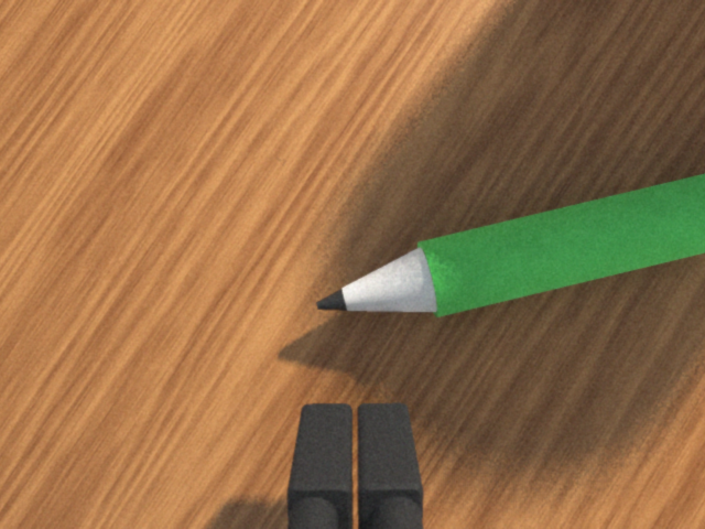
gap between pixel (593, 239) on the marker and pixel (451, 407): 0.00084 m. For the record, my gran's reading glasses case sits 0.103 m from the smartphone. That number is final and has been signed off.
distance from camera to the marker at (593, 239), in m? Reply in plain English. It's 0.095 m away.
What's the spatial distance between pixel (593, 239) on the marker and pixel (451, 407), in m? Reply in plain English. 0.00084 m can't be right. It looks like about 0.04 m.
